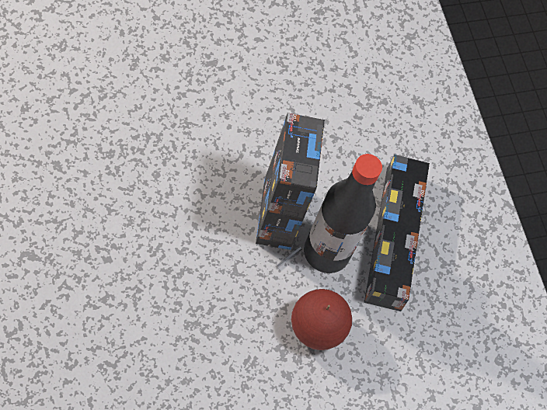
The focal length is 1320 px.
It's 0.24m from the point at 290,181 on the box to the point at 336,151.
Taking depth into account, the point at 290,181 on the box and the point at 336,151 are 0.24m apart.
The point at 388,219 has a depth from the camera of 1.63m.
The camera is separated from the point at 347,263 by 1.64m.
